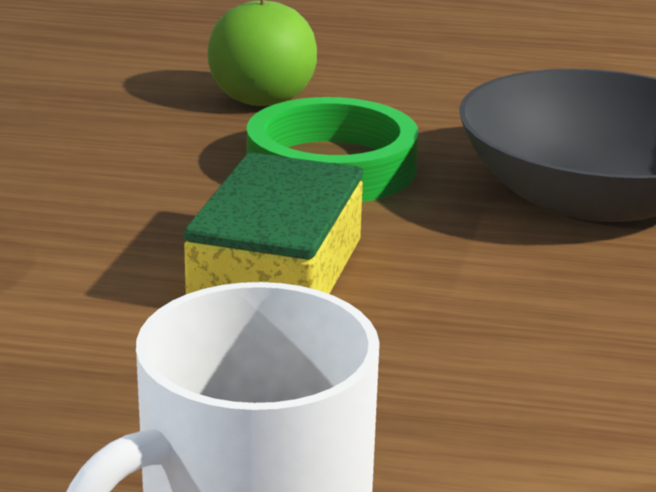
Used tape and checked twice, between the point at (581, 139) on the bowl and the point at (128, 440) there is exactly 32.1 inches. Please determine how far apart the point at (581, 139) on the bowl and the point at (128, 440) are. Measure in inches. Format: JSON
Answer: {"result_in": 32.1}
